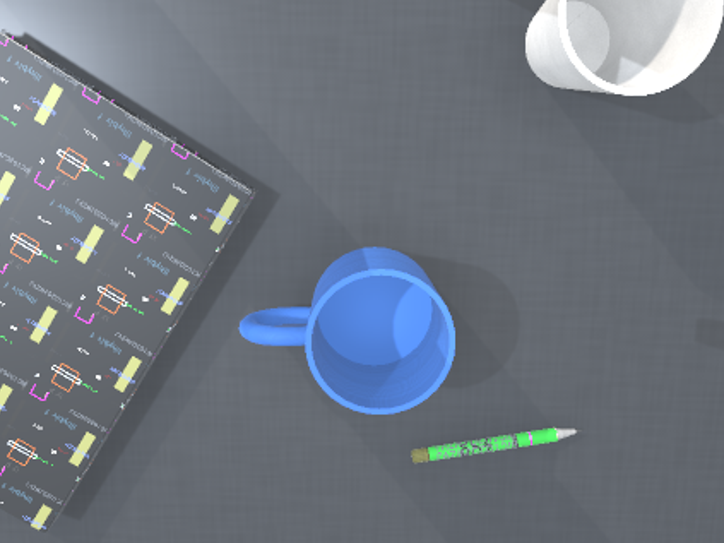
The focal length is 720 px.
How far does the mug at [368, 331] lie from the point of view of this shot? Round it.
It's roughly 42 cm from the lens.
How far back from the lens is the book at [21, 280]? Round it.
Roughly 39 cm from the viewpoint.
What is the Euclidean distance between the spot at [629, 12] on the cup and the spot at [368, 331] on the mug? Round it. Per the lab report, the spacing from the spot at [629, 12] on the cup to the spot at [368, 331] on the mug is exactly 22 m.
I think there's been a mix-up: it looks like 22 cm, not 22 m.
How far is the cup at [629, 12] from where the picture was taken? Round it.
I'd say 37 cm.
